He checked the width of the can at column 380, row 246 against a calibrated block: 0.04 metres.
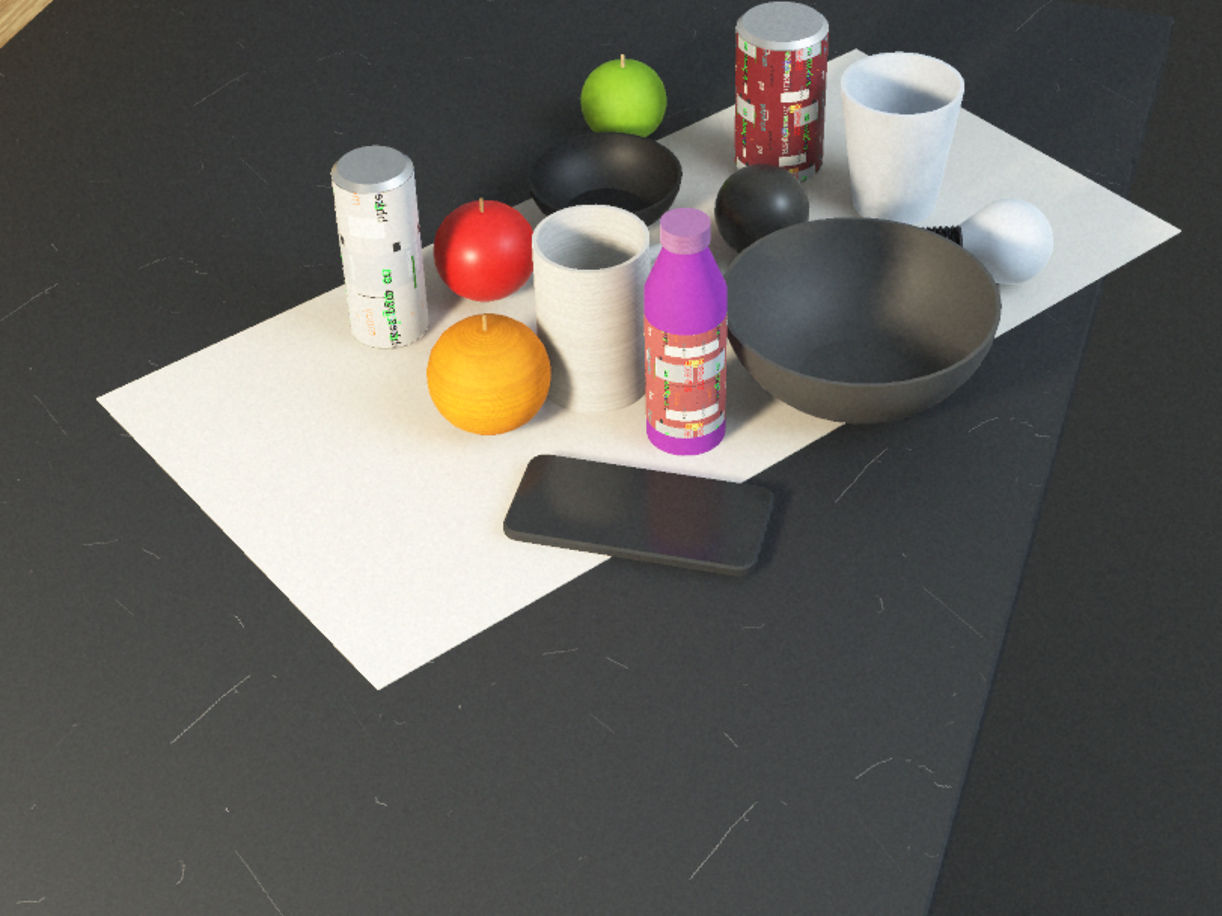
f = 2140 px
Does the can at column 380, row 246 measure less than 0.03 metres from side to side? No
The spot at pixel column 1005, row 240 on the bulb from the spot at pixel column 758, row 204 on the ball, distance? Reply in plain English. Measured in 3D, the distance from the spot at pixel column 1005, row 240 on the bulb to the spot at pixel column 758, row 204 on the ball is 0.13 metres.
